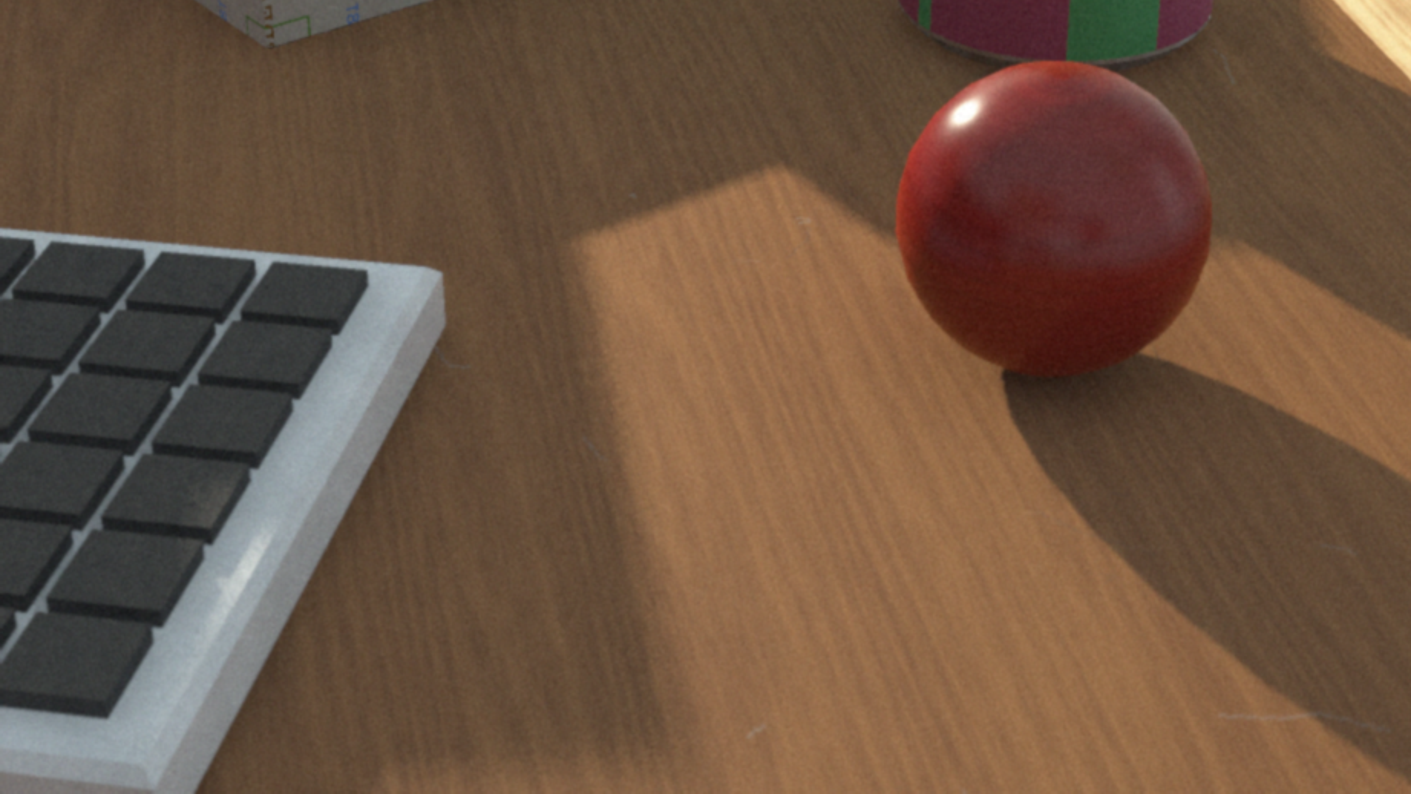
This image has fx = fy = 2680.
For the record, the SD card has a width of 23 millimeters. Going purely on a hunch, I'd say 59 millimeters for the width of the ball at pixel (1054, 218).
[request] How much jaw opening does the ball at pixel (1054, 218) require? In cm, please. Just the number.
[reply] 4.9
